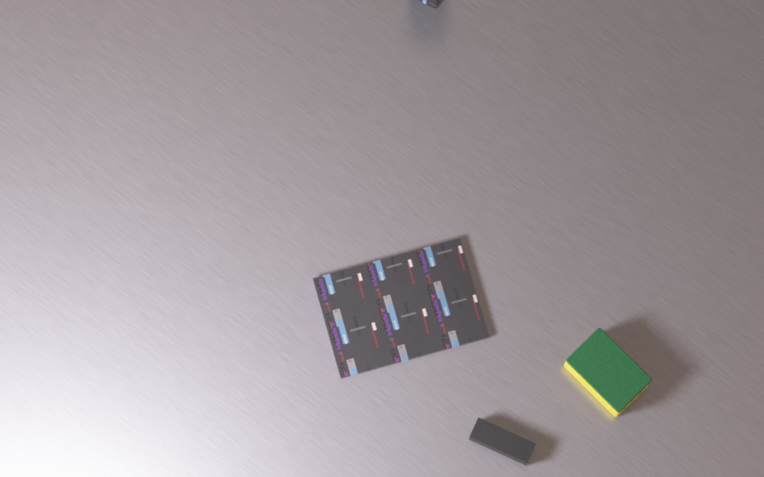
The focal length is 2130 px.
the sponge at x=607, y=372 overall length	0.1 metres.
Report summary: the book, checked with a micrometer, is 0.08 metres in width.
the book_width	0.08 metres.
